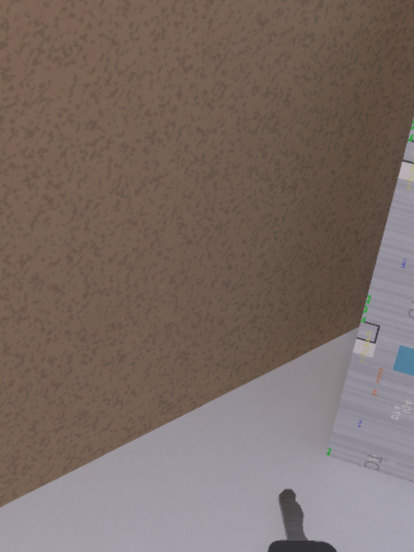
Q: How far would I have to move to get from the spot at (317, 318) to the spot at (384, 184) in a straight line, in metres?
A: 0.062 meters
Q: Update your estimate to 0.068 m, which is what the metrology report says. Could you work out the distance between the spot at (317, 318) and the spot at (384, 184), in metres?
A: 0.068 meters
